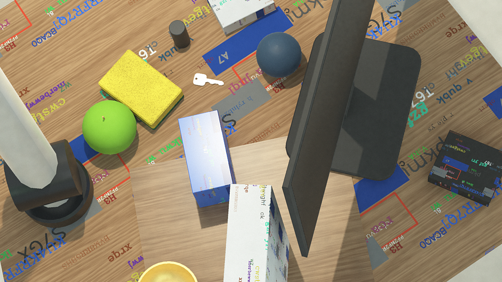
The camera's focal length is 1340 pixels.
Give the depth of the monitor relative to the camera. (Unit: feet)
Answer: The depth is 6.7 ft.
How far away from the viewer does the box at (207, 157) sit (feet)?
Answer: The camera is 6.5 ft from the box at (207, 157).
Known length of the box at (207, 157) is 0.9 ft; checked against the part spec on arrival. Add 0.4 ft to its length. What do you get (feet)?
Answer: That comes to 1.3 ft.
